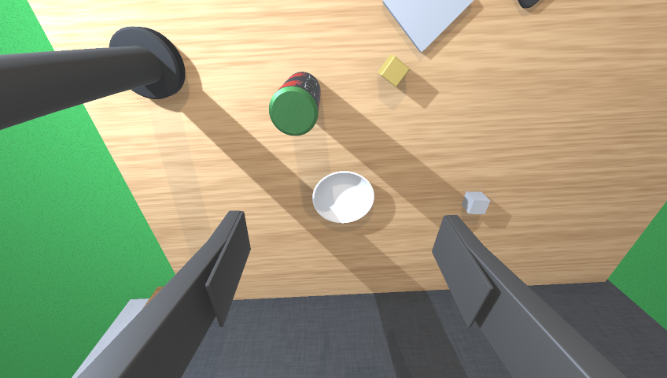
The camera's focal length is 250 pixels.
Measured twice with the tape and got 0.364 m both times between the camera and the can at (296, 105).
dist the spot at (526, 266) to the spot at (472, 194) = 0.393 m
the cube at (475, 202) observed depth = 0.632 m
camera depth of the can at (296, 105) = 0.364 m
